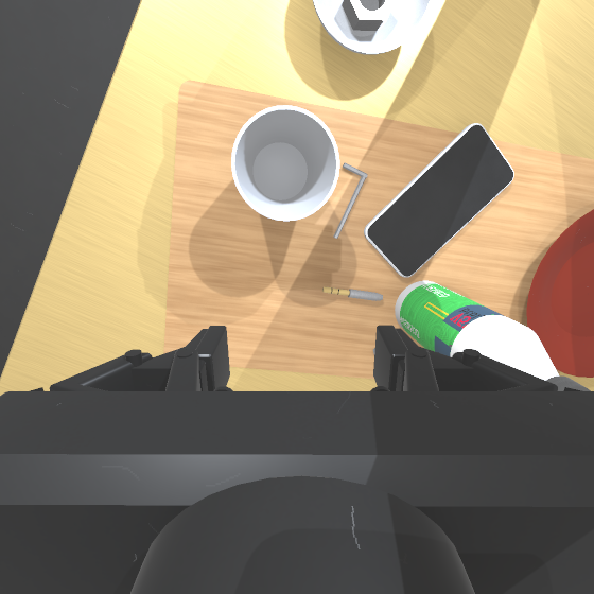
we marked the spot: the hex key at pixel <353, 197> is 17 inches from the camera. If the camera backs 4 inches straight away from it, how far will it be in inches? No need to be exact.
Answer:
That would be 21 inches.
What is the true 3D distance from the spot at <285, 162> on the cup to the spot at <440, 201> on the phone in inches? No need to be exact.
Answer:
I get 8 inches.
